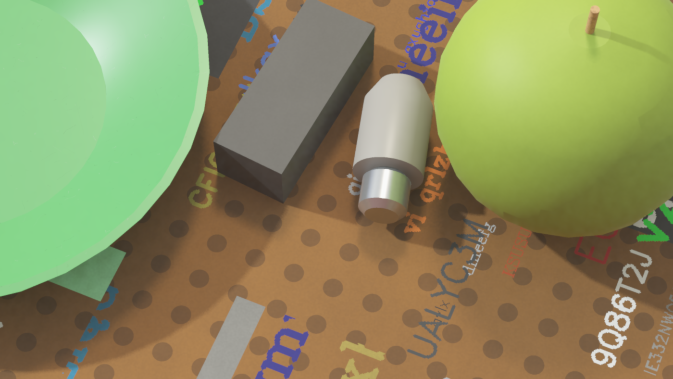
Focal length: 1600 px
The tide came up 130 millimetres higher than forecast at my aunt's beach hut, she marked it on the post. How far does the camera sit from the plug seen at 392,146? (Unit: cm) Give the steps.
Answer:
True span: about 2.1 cm
Endpoints: (357, 142), (426, 154)
Apparent span = sqrt((426 - 357)^2 + (154 - 142)^2) = 70 px
Distance from the camera = focal length * true span / apparent span = 1600 * 2.1 / 70 = 48.0 cm
